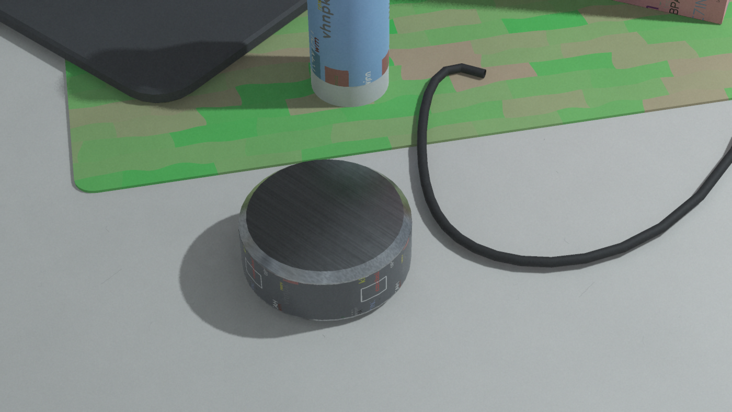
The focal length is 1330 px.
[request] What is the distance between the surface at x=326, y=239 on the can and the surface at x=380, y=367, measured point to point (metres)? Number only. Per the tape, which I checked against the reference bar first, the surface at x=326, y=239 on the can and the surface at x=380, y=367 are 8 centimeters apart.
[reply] 0.08
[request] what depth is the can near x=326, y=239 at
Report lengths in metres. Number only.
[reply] 0.769
